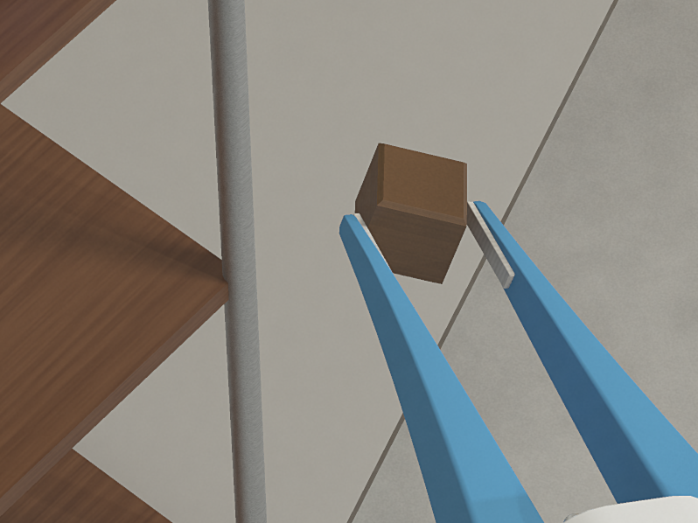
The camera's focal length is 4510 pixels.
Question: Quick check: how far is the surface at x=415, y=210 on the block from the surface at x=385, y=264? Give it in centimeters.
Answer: approx. 1.8 centimeters

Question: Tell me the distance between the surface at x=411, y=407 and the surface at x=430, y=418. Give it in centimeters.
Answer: approx. 1.3 centimeters

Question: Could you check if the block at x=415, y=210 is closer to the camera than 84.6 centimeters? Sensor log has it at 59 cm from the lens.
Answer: yep

